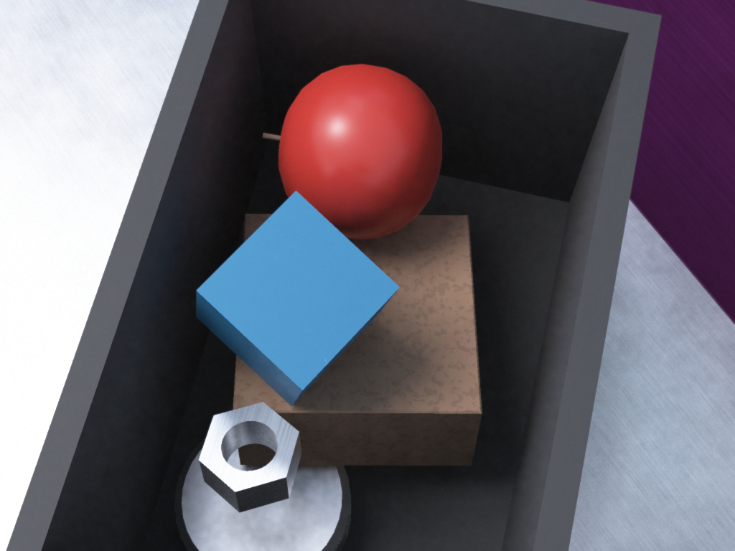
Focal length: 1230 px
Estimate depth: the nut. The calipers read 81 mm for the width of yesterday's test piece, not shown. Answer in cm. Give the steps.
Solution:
Physical size ~ 4.3 cm
Endpoints: (202, 470), (300, 443)
Apparent size = sqrt((300 - 202)**2 + (470 - 443)**2) = 102 px
Distance = focal length * physical size / apparent size = 1230 * 4.3 / 102 = 51.9 cm
